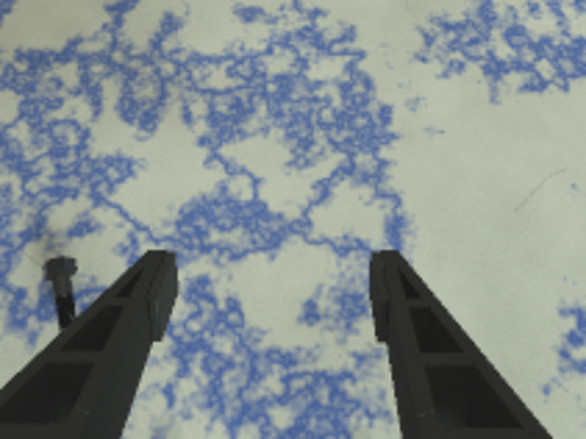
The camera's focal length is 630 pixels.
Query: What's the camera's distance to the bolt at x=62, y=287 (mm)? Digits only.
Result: 199
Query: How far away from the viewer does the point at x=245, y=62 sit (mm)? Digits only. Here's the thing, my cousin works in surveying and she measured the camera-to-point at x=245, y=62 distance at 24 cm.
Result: 240
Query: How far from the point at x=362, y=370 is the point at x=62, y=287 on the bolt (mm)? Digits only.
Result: 98
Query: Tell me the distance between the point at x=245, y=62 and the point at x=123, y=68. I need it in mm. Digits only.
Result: 47
